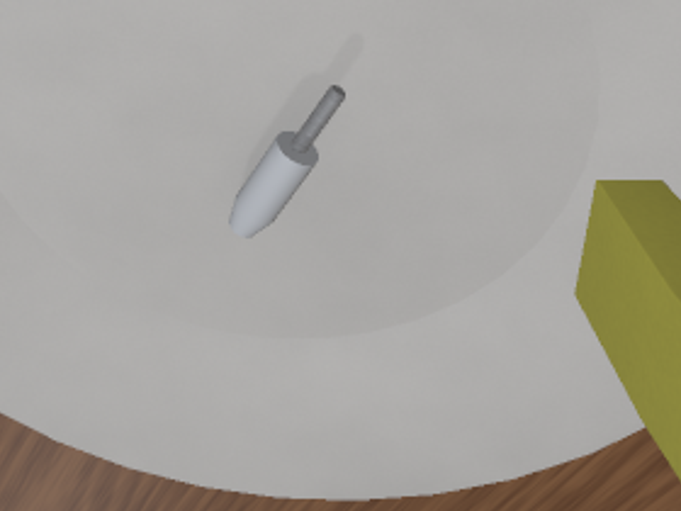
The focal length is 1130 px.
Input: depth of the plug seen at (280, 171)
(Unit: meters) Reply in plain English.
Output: It's roughly 0.248 meters from the lens.
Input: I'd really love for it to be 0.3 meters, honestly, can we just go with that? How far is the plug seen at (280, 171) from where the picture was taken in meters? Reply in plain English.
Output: That's 0.248 meters.
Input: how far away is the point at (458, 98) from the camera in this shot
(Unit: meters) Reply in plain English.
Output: Depth: 0.245 meters.
